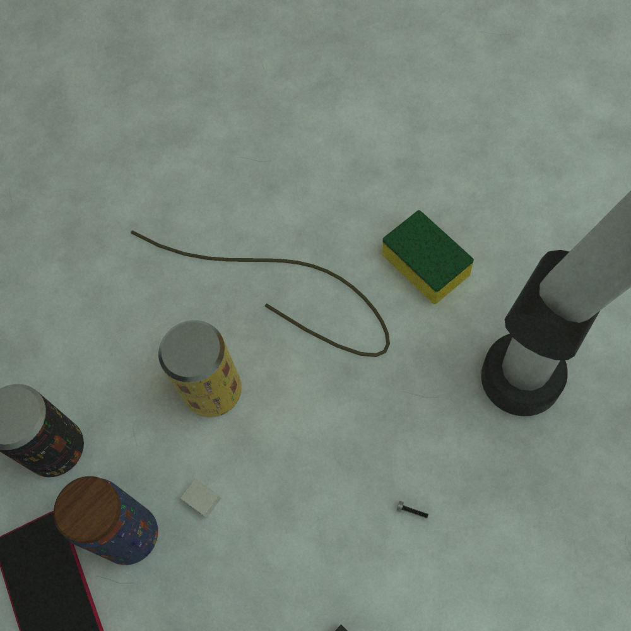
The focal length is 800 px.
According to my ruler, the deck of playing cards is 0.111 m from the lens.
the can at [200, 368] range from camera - 0.773 m
